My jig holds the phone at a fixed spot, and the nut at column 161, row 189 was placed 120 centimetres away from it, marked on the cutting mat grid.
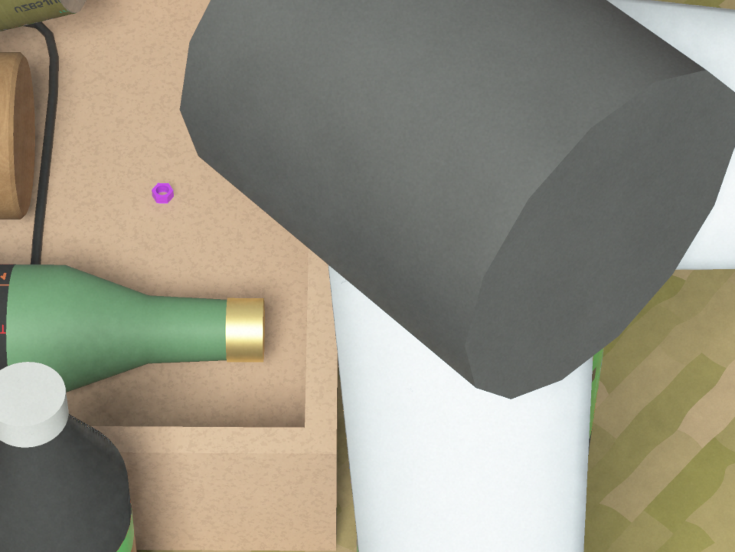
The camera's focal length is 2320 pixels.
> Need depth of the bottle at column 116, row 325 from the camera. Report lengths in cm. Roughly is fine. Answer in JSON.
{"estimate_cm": 108}
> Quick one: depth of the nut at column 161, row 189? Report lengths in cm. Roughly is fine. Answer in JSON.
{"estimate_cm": 120}
